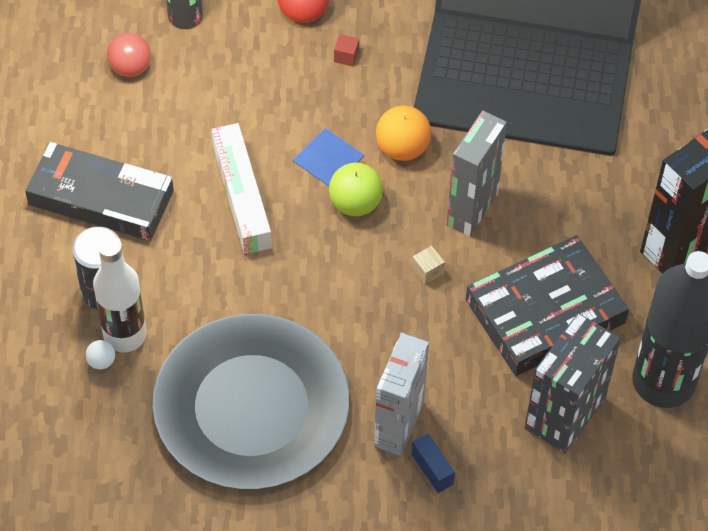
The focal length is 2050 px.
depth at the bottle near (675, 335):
2.61 m
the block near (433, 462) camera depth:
2.69 m
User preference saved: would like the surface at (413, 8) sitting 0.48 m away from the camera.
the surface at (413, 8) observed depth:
3.12 m
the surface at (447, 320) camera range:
2.84 m
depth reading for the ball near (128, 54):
3 m
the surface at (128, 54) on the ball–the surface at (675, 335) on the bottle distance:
0.93 m
